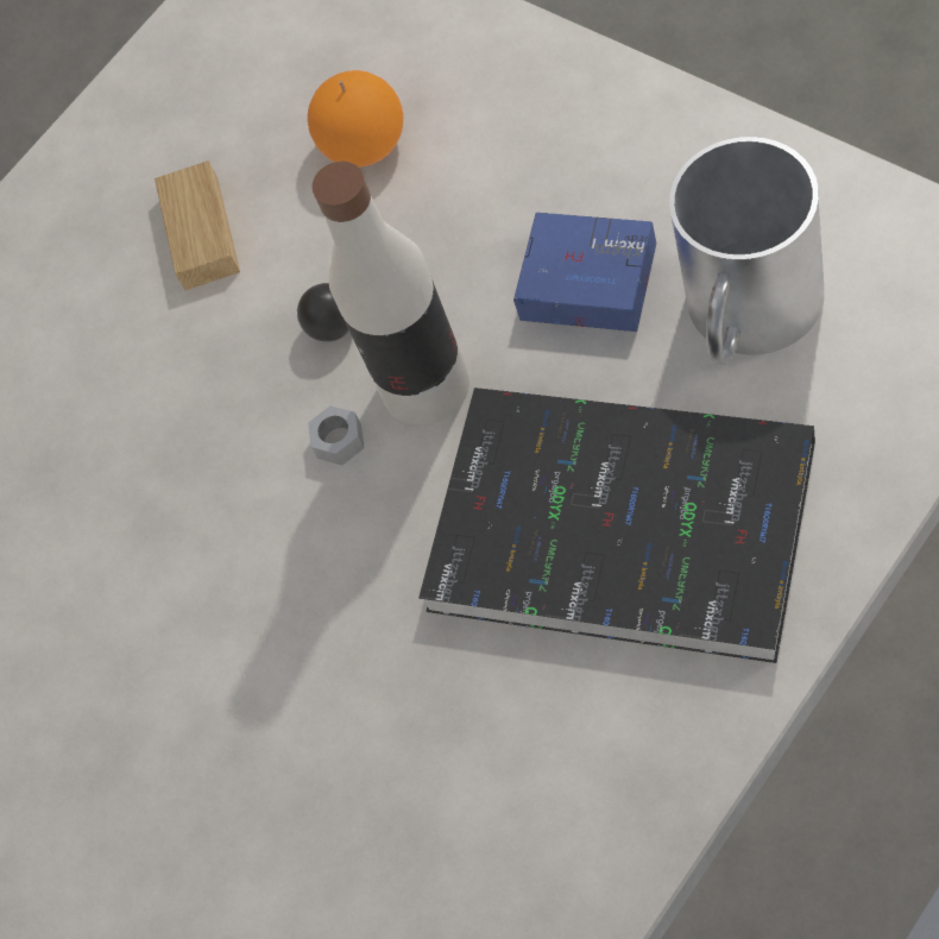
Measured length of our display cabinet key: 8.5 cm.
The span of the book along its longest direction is 22.2 cm.
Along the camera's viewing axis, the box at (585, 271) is 126.9 cm out.
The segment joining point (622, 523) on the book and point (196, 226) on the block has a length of 39.2 cm.
